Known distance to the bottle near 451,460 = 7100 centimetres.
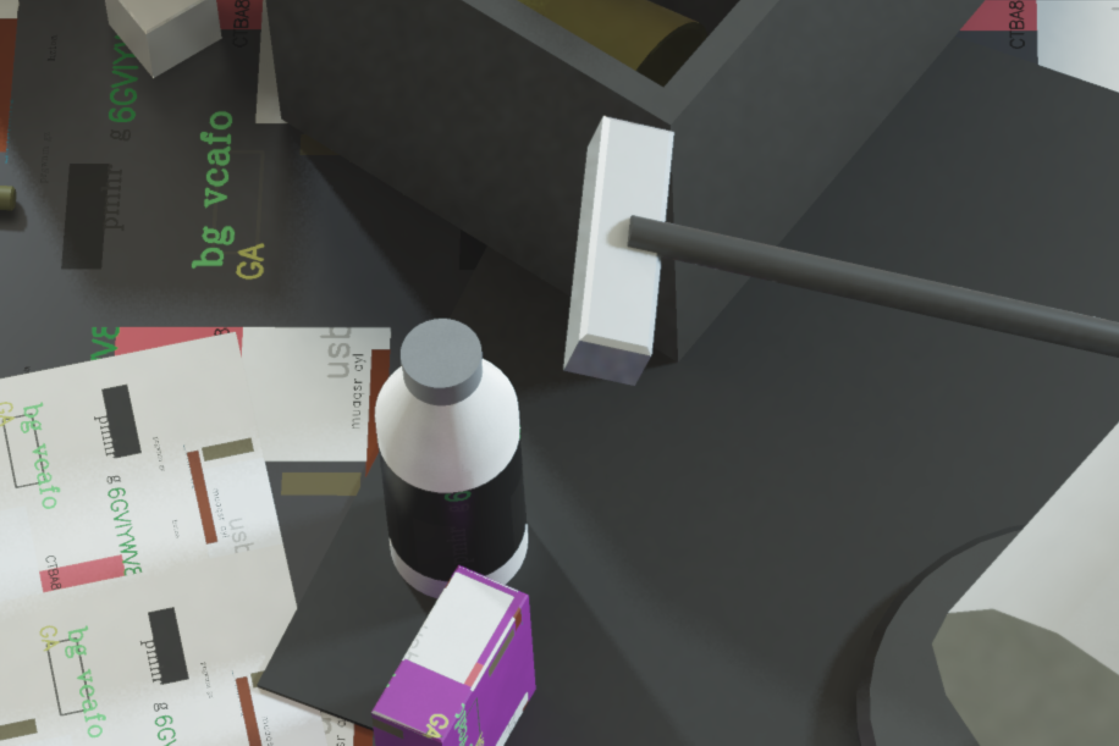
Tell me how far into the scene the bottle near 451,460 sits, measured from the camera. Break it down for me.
7100 centimetres can't be right, so I'll go by the picture.
Physical size ≈ 5.3 cm
Edges: (380, 464), (521, 449)
Apparent size = √((521 − 380)² + (464 − 449)²) = 142 px
Focal length ≈ 6070 px
Distance = focal length × physical size ÷ apparent size = 6070 × 5.3 ÷ 142 = 226.6 cm
